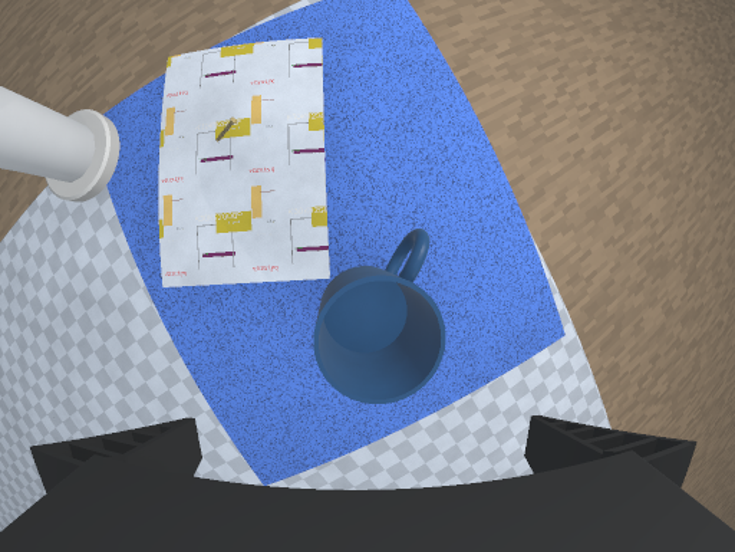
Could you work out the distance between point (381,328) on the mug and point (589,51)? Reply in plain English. Somewhere around 129 centimeters.
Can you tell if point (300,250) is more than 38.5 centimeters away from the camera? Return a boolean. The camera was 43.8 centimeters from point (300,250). True
